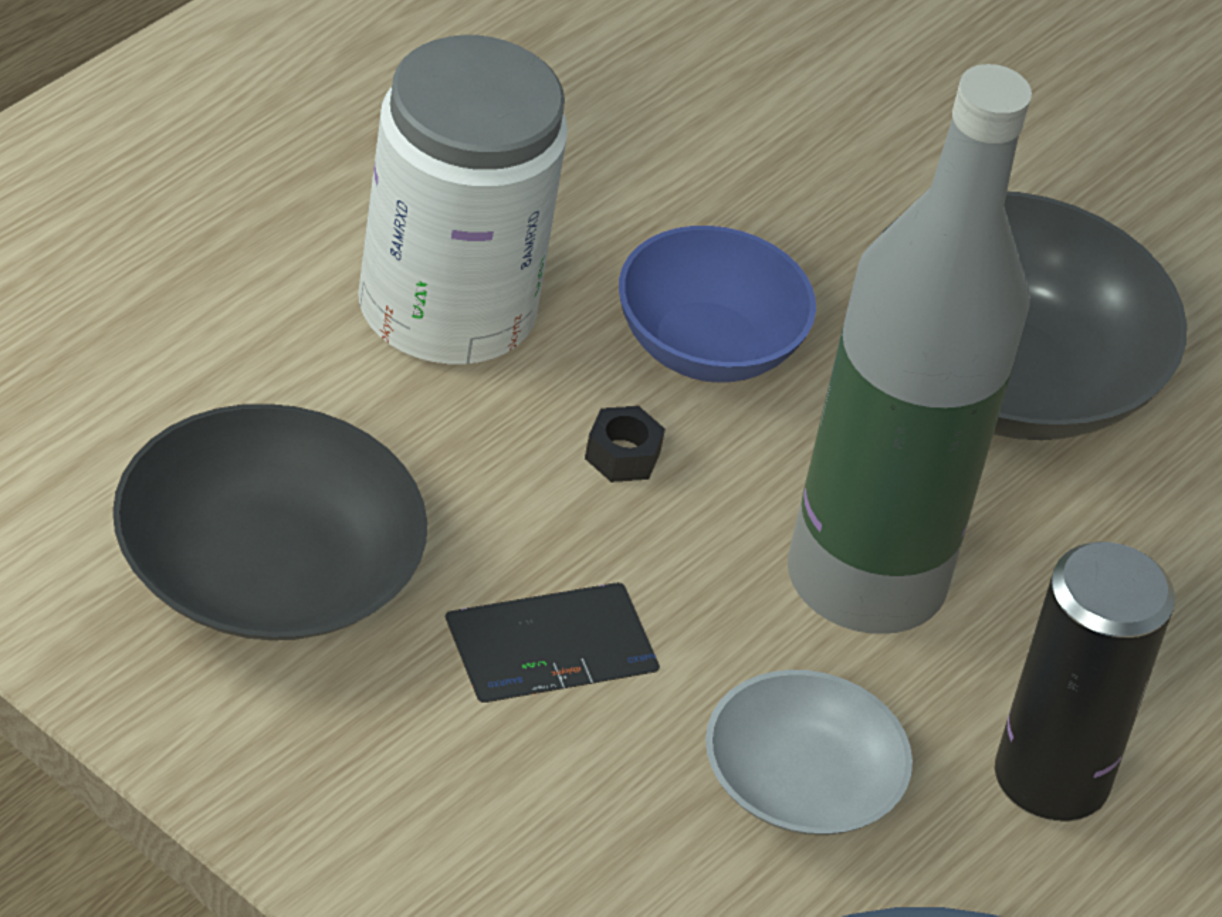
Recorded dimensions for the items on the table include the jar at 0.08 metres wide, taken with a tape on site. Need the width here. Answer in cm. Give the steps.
Real size = 8.0 cm (your figure)
There's nothing to calculate: the width is 8.0 cm.
